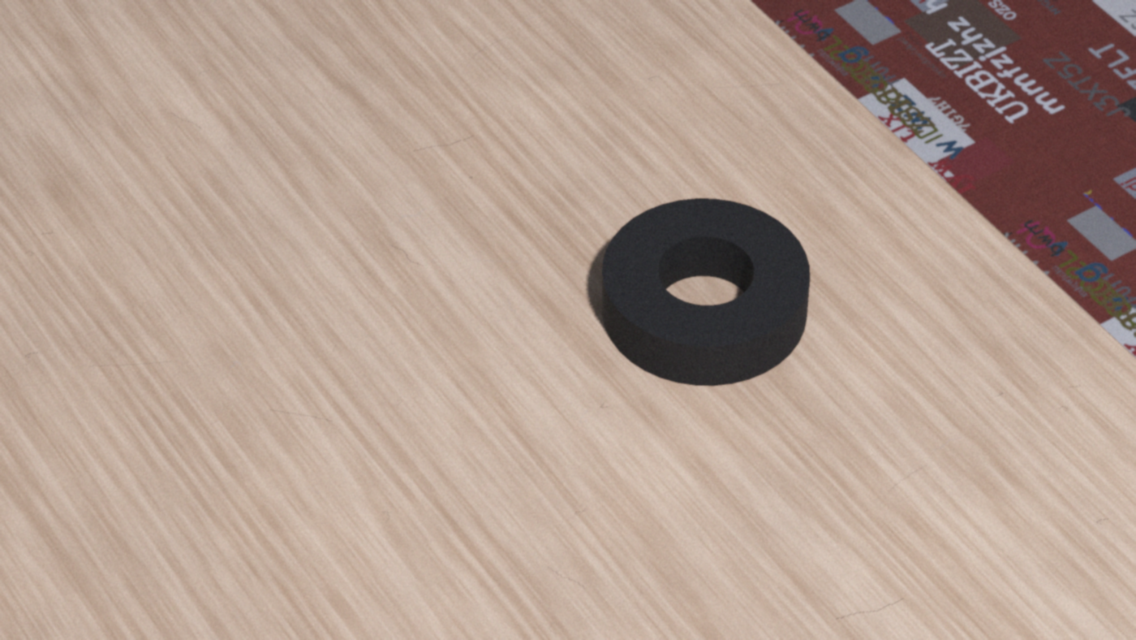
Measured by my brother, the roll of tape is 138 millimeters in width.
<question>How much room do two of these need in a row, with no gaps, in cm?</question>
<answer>27.6 cm</answer>
